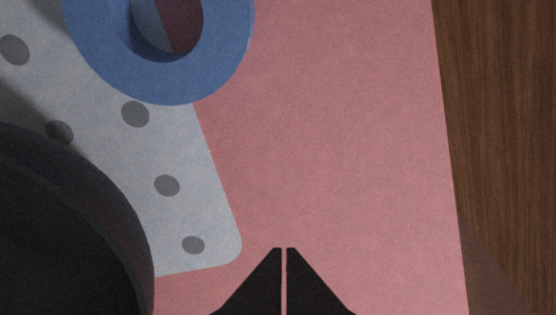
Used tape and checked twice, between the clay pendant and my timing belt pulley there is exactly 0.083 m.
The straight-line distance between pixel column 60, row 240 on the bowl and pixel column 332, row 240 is 0.14 m.
